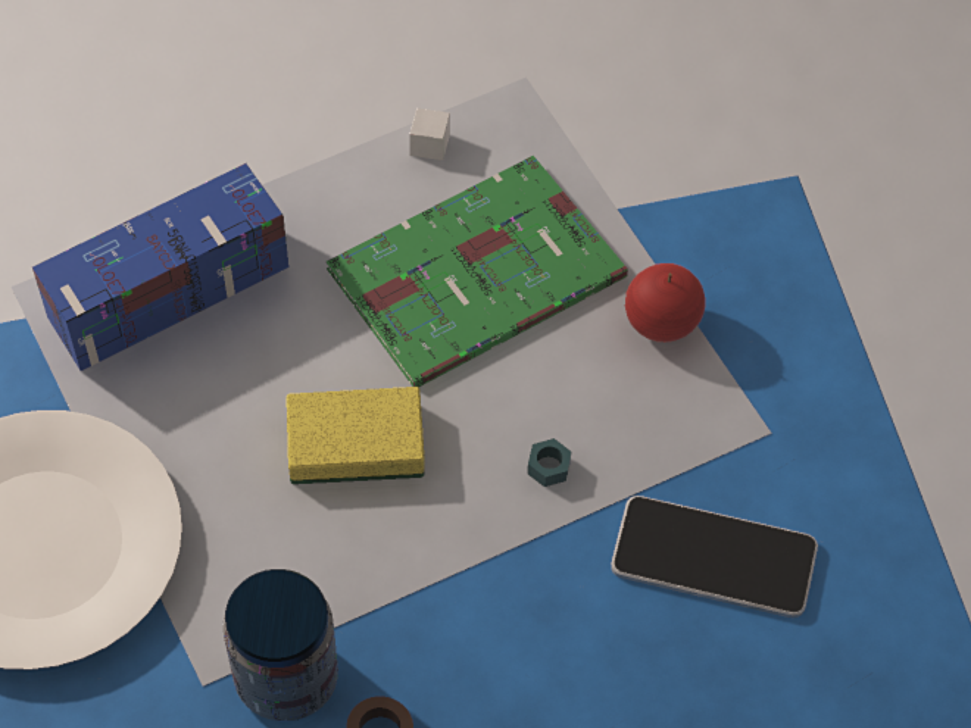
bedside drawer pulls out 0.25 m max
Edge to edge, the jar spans 0.08 m.
